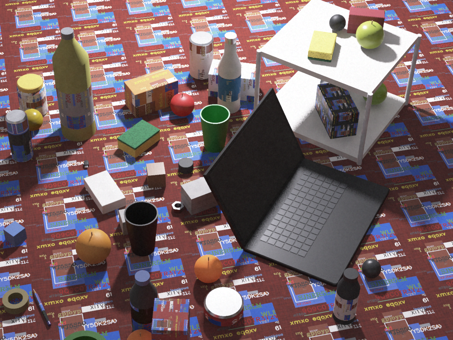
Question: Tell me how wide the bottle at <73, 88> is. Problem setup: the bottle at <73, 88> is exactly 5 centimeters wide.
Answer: 5 centimeters

